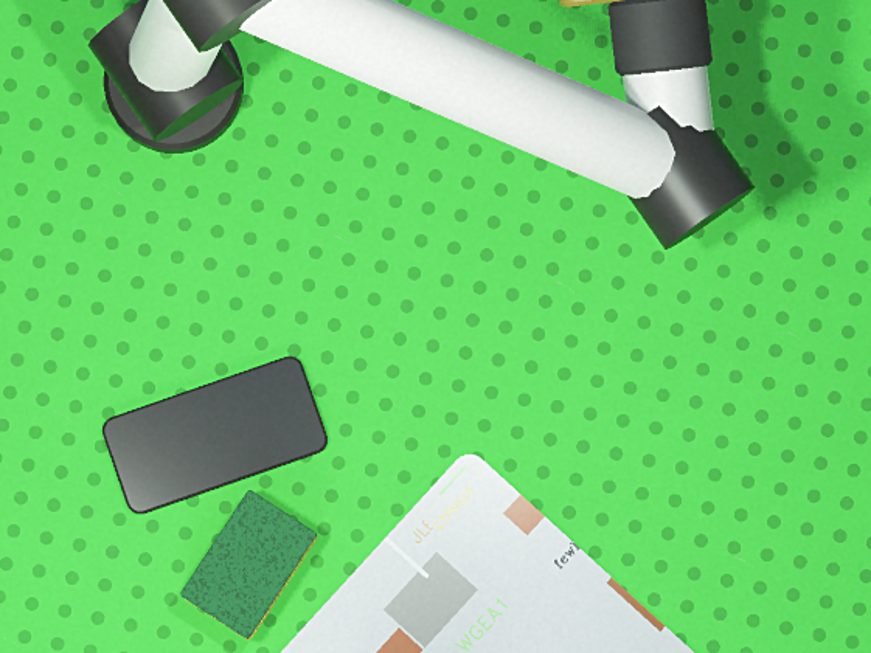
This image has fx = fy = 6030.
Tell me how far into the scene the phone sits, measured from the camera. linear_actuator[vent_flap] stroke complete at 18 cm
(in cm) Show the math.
Physical span ≈ 7.4 cm
Edges: (198, 386), (231, 483)
Span in the image = √((231 - 198)² + (483 - 386)²) = 102 px
Depth = focal length × physical span / span in the image = 6030 × 7.4 / 102 = 437.5 cm
